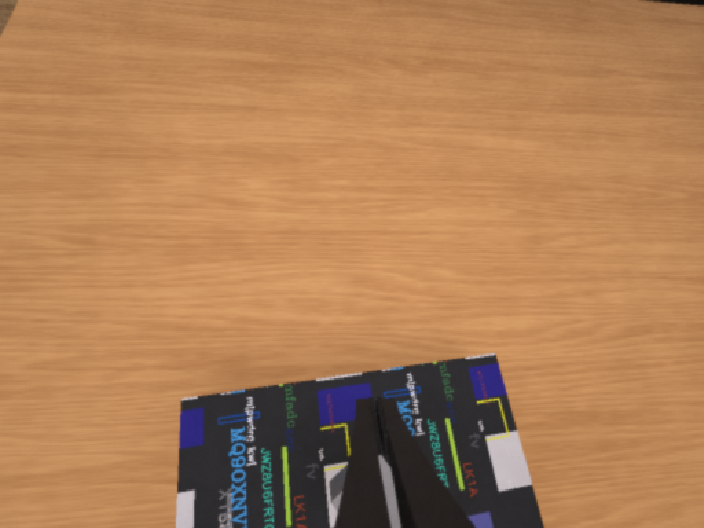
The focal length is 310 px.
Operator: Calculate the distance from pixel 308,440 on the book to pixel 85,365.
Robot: 149 millimeters.
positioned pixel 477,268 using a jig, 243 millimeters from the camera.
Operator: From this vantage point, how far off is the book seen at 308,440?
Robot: 163 millimeters.
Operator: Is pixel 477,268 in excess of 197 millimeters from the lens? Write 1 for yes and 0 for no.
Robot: 1
